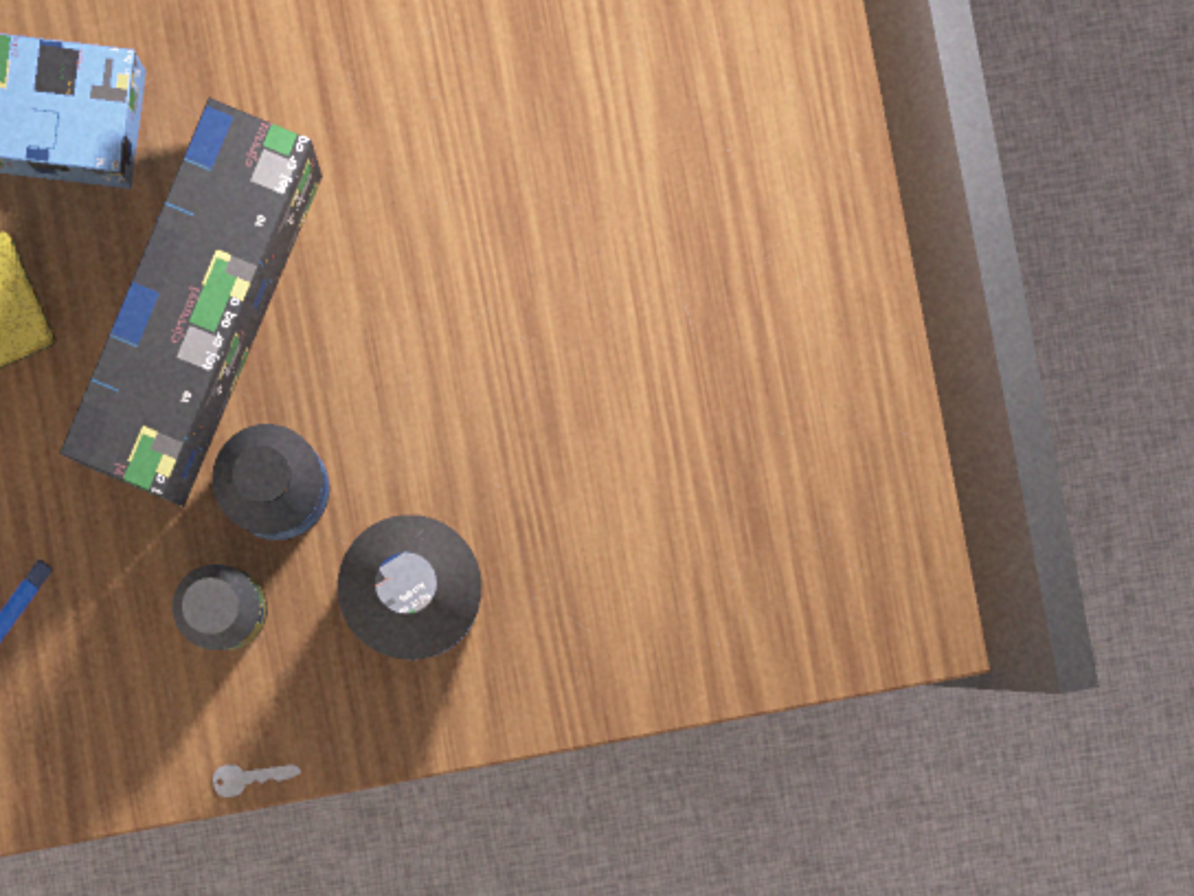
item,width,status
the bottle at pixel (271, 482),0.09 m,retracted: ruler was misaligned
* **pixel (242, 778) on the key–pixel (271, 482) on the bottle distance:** 0.24 m.
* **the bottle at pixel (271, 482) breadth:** 0.06 m.
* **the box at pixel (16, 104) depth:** 2.16 m.
